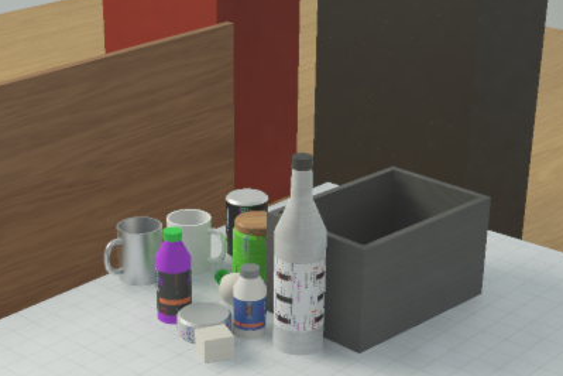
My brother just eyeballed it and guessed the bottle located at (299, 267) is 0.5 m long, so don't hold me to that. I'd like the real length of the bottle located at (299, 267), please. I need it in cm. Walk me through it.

Distance from the camera ≈ 175.2 cm
Opposite edges: (296, 354), (303, 153)
Size in the image = √((303 - 296)² + (354 - 153)²) = 201 px
Focal length ≈ 1200 px
True size = distance from the camera · size in the image / focal length = 175.2 · 201 / 1200 = 29.3 cm
